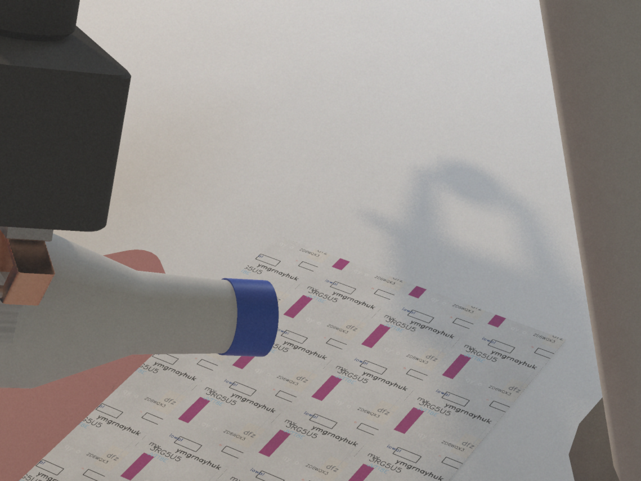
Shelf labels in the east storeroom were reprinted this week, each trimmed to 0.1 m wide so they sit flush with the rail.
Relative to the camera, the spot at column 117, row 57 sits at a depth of 1.6 m.
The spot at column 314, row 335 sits 1.3 m from the camera.
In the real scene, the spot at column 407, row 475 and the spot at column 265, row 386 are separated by 0.1 m, point to point.
